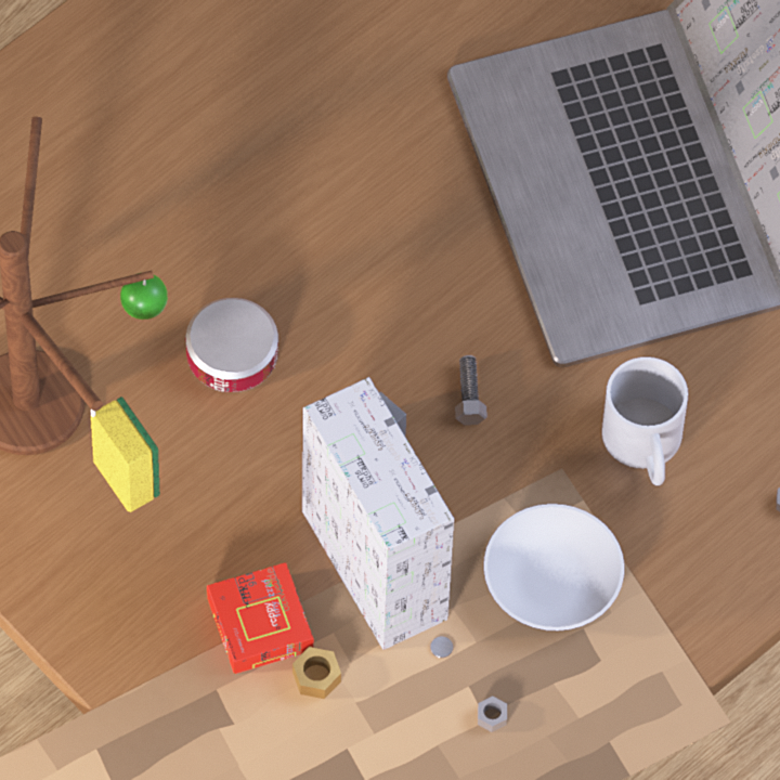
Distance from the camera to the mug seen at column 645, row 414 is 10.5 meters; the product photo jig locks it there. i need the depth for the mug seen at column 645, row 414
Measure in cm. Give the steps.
Distance from the camera ~ 1050.0 cm, as given
So the depth is 1050.0 cm.
